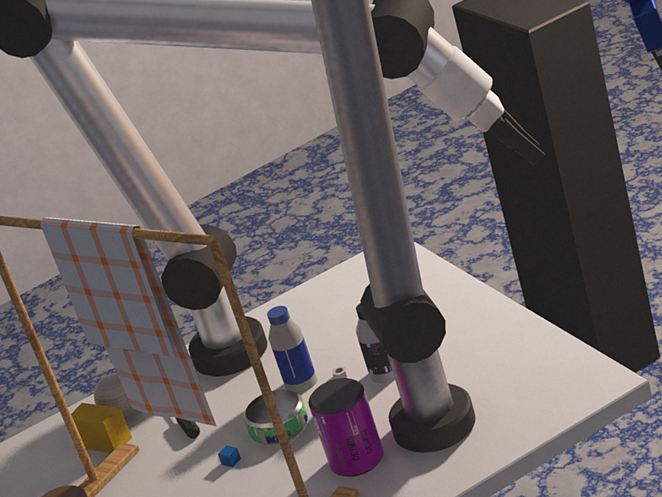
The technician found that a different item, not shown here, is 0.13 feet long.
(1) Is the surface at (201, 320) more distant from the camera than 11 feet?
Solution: No
